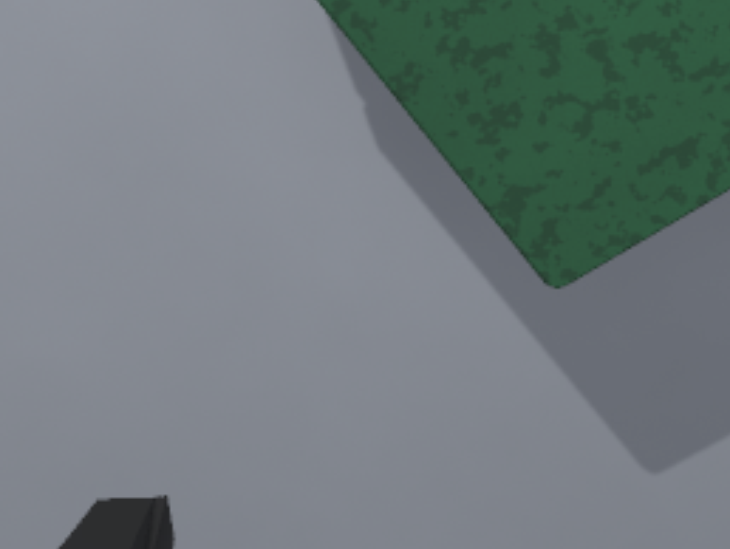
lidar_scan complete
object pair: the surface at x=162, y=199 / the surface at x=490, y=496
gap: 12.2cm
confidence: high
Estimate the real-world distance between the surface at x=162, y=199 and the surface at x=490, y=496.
12.2cm
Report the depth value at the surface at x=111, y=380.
43cm
